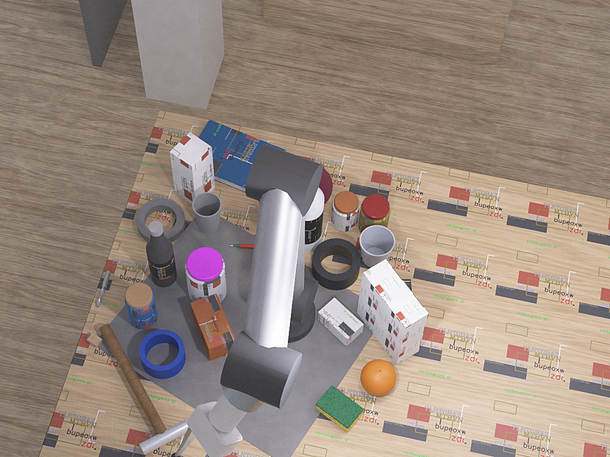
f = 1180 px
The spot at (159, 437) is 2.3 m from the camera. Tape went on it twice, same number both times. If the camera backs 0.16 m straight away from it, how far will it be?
2.46 m
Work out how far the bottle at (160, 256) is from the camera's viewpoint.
2.38 m
